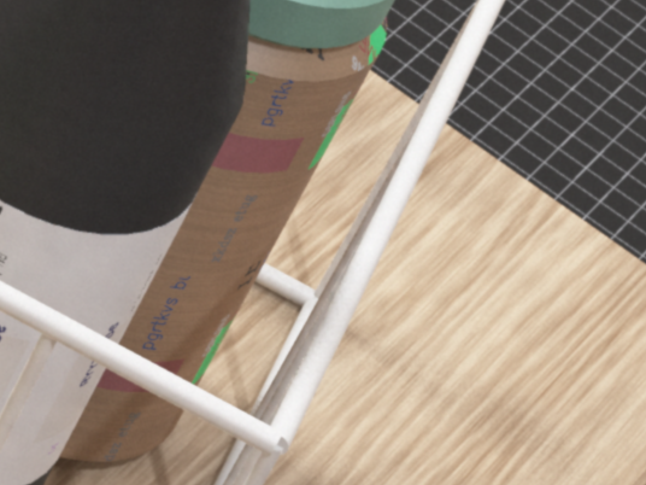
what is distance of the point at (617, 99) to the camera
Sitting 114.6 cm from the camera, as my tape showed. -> The camera is 114.6 cm from the point at (617, 99).
